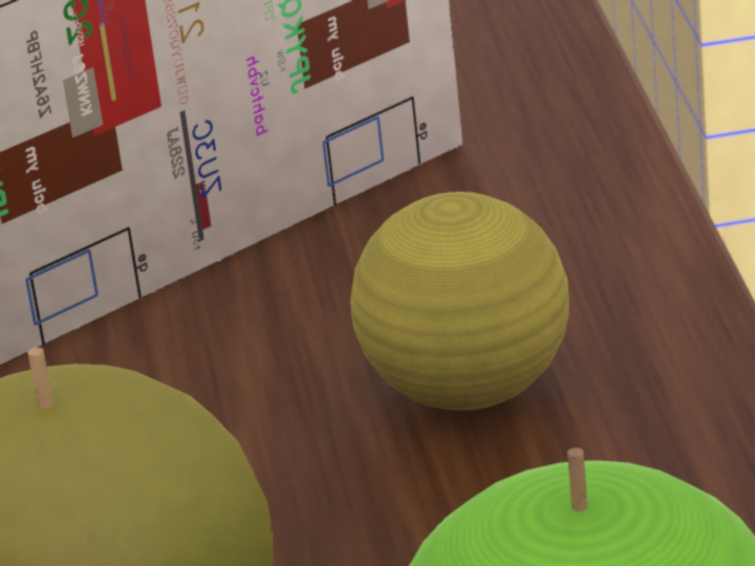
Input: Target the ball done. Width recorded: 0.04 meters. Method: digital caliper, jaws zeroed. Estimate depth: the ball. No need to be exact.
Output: 0.55 meters.
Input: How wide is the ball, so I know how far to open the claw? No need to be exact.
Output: 0.04 meters.
